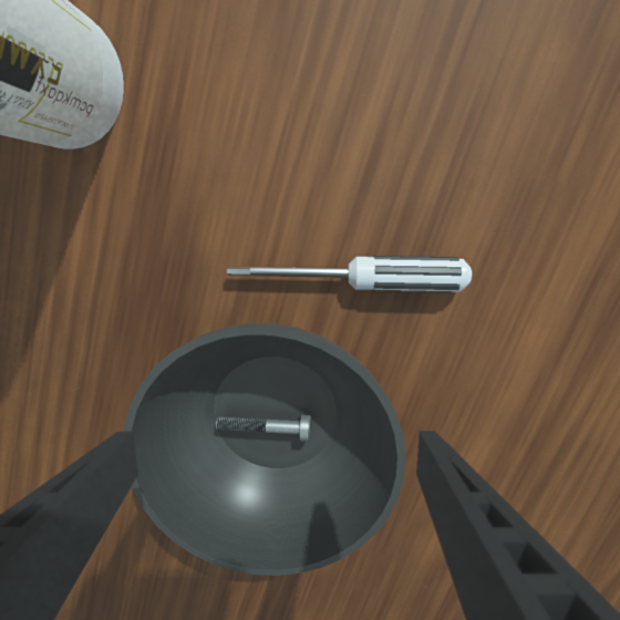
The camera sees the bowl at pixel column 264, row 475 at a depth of 0.189 metres.
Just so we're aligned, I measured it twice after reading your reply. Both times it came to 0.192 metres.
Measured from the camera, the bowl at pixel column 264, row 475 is 0.192 metres away.
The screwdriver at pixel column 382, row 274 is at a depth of 0.158 metres.
